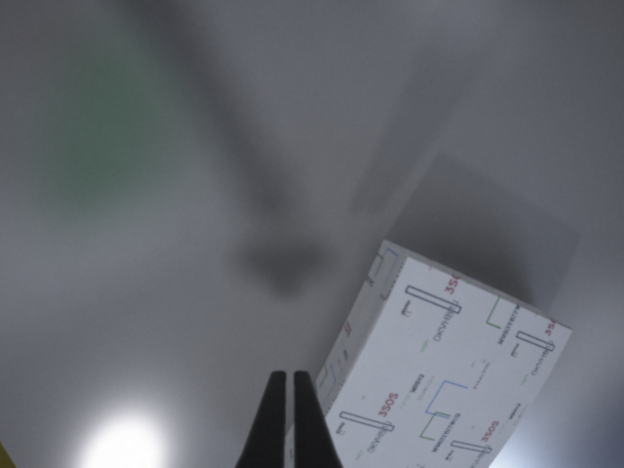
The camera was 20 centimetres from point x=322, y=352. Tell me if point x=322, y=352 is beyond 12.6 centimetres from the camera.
yes
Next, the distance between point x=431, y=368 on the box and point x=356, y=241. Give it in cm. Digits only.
7
